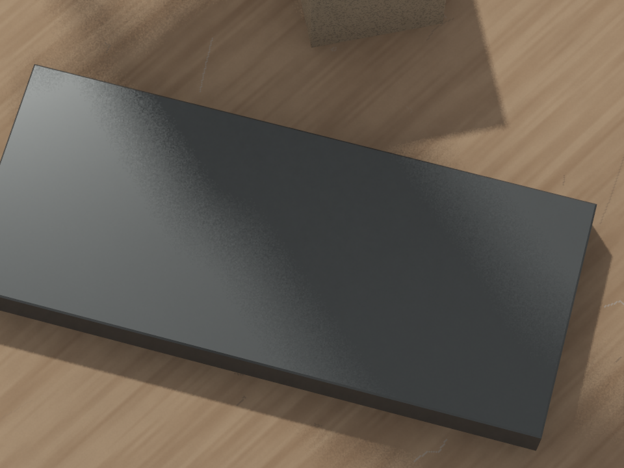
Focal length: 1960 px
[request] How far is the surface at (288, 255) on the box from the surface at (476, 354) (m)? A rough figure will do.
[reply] About 0.09 m.
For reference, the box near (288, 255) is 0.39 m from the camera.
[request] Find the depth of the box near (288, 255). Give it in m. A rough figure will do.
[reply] 0.39 m.
